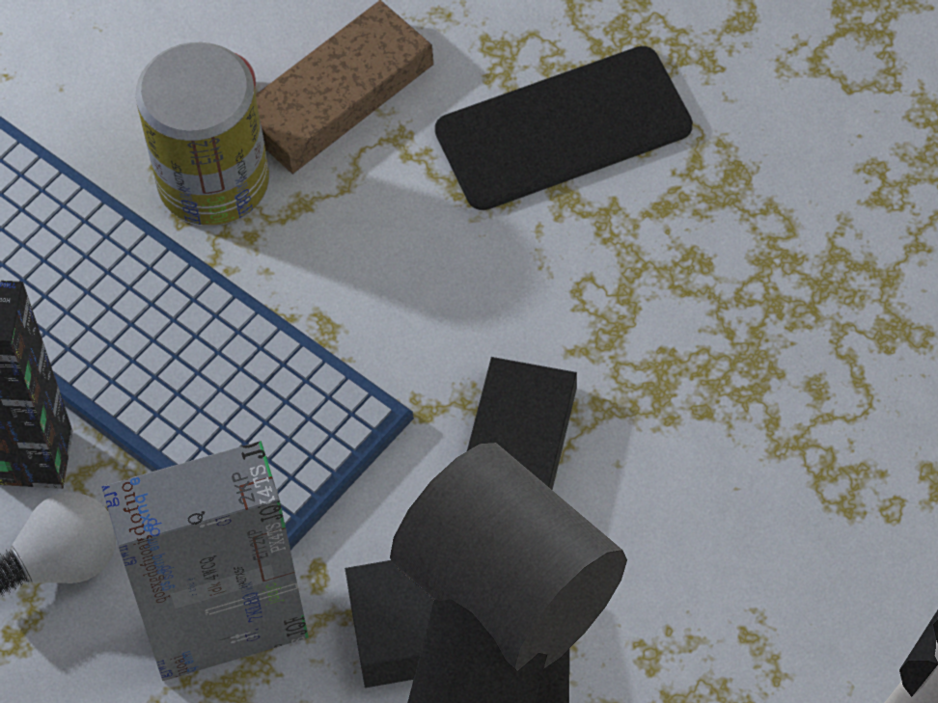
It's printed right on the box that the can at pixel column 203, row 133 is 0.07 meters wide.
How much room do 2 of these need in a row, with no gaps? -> 0.14 meters
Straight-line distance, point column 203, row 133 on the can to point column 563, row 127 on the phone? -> 0.25 meters
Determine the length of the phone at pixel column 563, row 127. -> 0.16 meters
